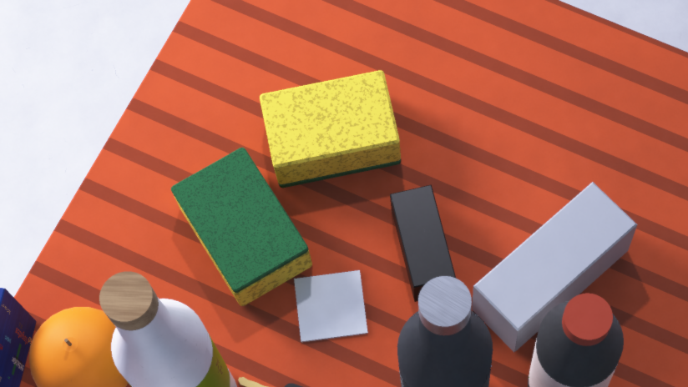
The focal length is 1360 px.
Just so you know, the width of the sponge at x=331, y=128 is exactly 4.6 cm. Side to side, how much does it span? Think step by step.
Real size = 4.6 cm (from the question)
No estimate is needed, so the answer is 4.6 cm.
